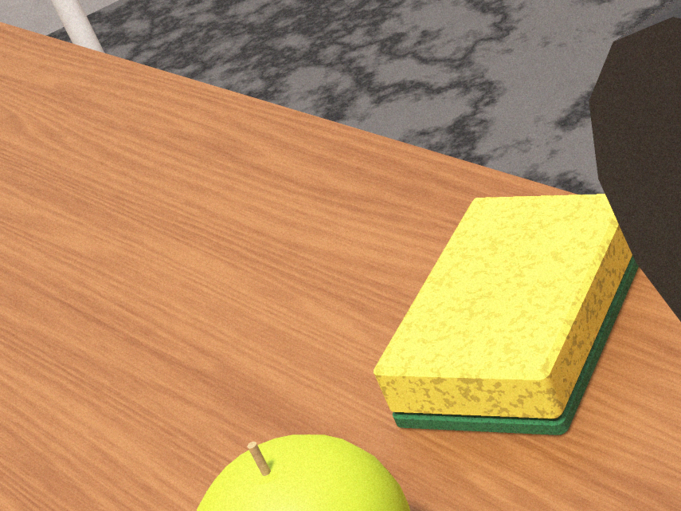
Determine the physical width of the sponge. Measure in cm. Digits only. 6.4
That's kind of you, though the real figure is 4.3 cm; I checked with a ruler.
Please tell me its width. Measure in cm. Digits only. 4.3
